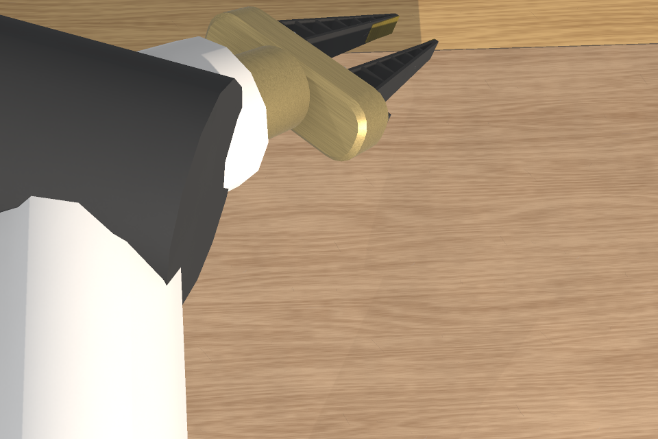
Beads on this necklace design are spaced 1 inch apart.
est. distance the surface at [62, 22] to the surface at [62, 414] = 70 inches.
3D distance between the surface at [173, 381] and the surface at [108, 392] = 1 inch.
